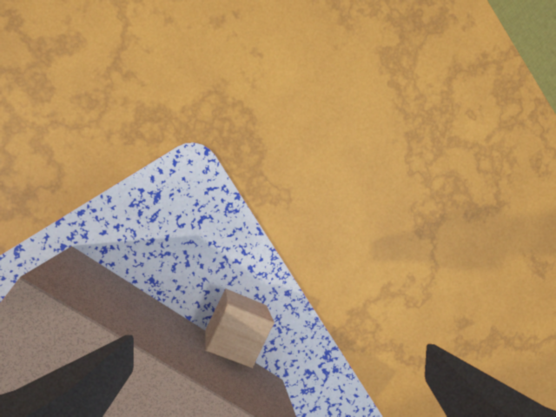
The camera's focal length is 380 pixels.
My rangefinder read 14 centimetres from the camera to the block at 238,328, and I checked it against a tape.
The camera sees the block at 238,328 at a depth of 14 centimetres.
